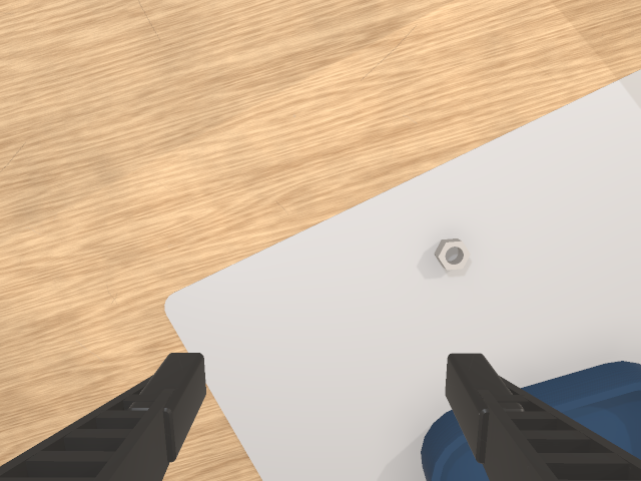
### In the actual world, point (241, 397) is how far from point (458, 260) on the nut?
About 18.4 cm.

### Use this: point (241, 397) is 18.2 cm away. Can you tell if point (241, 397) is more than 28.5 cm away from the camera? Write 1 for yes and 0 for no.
0

